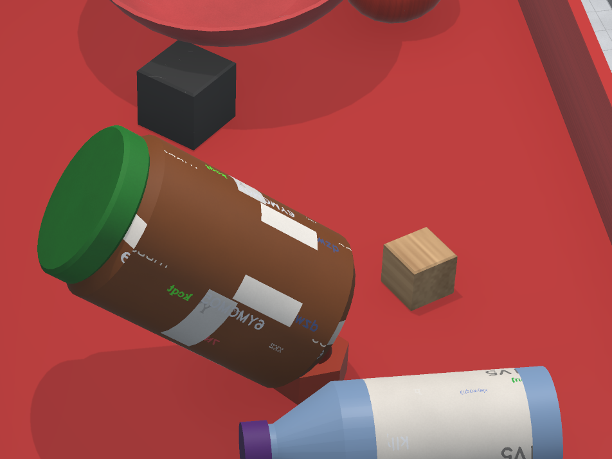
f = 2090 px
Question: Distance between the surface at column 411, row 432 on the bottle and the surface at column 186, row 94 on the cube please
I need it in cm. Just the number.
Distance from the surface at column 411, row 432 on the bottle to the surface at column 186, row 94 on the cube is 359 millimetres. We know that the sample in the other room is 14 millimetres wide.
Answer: 35.9

